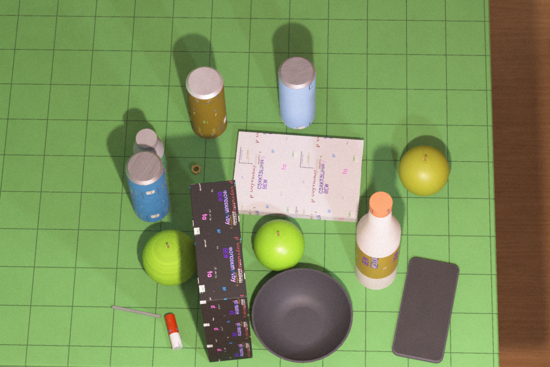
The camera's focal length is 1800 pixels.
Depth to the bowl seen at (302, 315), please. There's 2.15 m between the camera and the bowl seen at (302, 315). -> It's 2.15 m away.
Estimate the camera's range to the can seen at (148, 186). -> 2.11 m from the camera.
